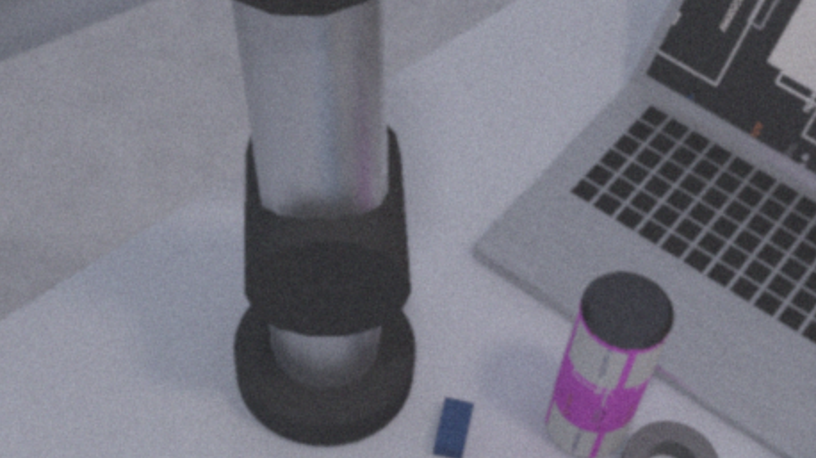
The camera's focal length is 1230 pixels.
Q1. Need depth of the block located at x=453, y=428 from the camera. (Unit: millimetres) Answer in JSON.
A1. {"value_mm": 769}

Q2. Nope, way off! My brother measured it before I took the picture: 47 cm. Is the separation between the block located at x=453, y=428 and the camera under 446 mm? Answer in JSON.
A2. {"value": false}

